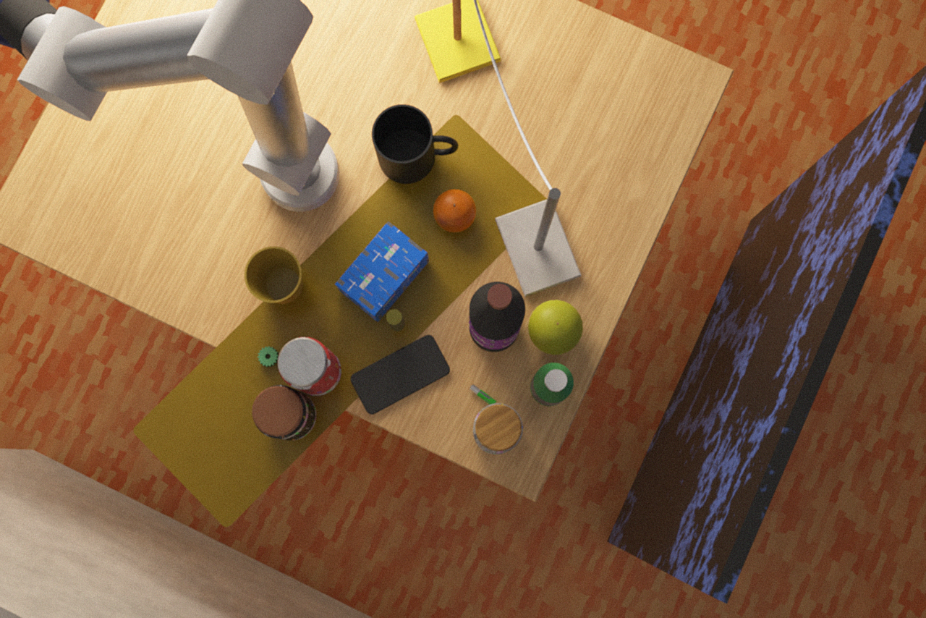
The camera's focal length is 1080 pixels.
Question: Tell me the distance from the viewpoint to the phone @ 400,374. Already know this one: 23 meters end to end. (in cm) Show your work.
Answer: 23 meters can't be right, so I'll go by the picture.
Actual size ≈ 13.9 cm
Edge pixels: (359, 396), (441, 352)
Size in pixels = √((441 − 359)² + (396 − 352)²) = 93 px
Depth = focal length × actual size ÷ size in pixels = 1080 × 13.9 ÷ 93 = 161.4 cm
